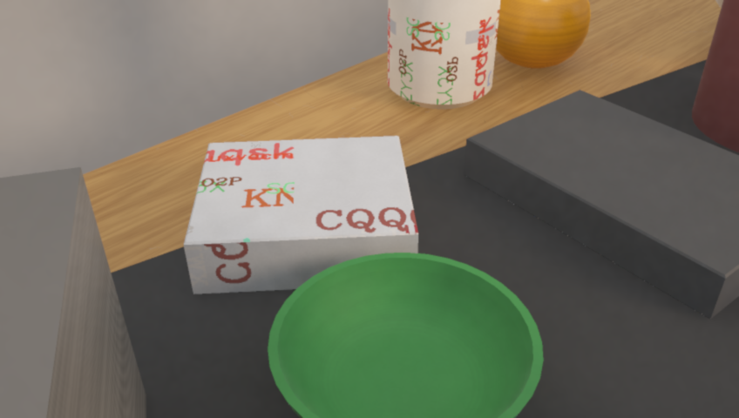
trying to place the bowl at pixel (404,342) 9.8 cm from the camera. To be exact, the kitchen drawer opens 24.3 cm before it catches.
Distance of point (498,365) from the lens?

about 23.3 cm

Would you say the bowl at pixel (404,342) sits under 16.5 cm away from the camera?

no

